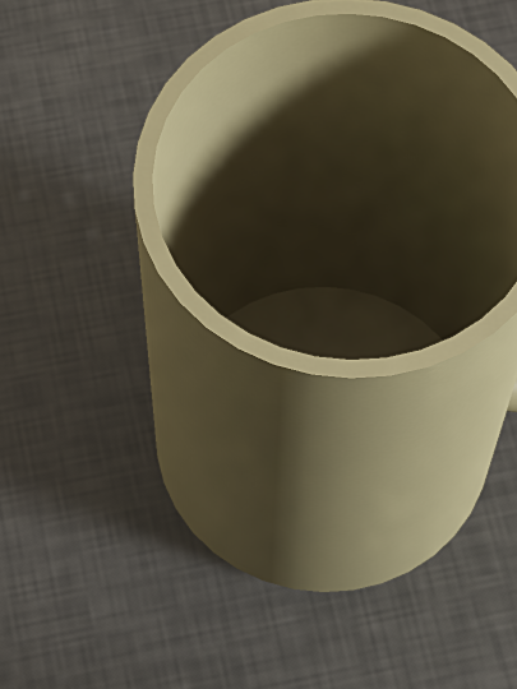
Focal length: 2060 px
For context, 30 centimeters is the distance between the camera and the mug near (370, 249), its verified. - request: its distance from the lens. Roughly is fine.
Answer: That's given as 30 centimeters.
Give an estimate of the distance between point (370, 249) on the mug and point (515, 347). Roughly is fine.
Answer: I get 6 centimeters.
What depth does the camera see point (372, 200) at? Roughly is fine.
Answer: The depth is 29 centimeters.
